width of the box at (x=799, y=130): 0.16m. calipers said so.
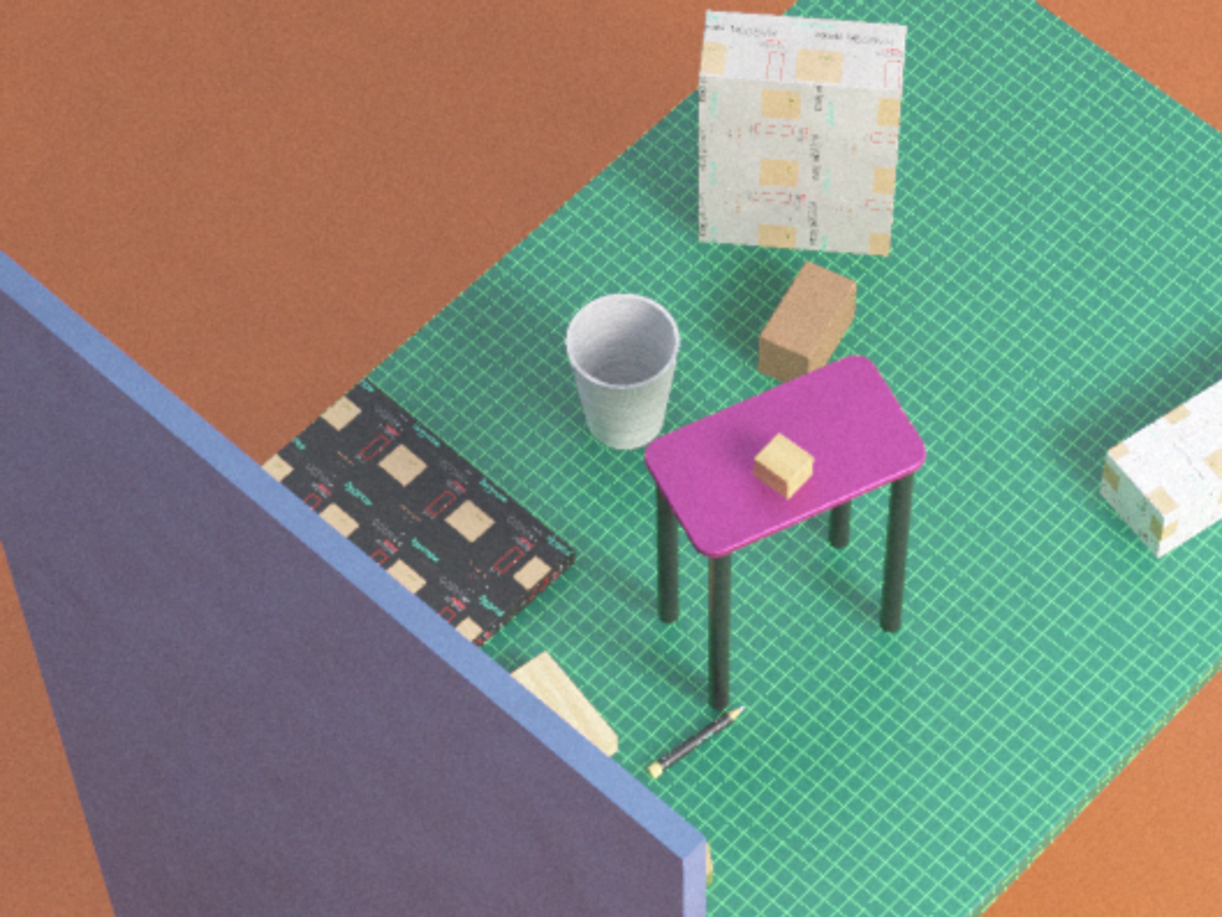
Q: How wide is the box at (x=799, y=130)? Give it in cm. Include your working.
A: True size = 16.0 cm (as stated)
There's nothing to calculate: the width is 16.0 cm.
